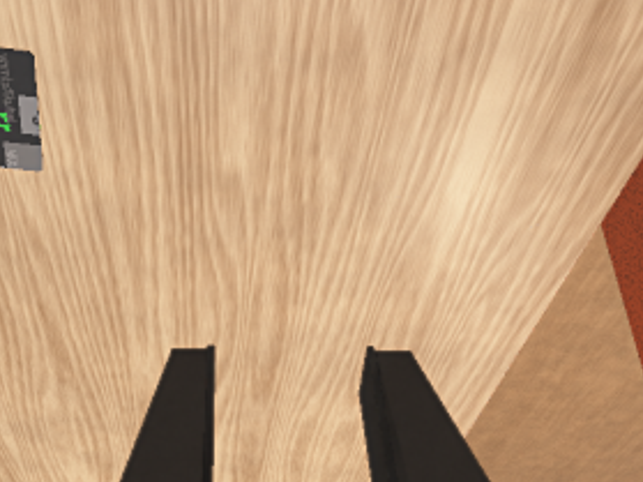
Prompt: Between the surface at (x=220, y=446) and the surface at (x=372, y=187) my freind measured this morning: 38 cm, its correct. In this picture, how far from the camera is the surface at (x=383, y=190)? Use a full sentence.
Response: Measured from the camera, the surface at (x=383, y=190) is 48.6 cm away.

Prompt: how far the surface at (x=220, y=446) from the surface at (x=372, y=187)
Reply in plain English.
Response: Straight-line distance, the surface at (x=220, y=446) to the surface at (x=372, y=187): 38 cm.

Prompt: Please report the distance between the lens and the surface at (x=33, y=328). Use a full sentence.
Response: Measured from the camera, the surface at (x=33, y=328) is 59.6 cm away.

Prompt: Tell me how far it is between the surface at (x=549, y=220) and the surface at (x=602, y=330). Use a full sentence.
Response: A straight line from the surface at (x=549, y=220) to the surface at (x=602, y=330) would be 186.5 cm long.

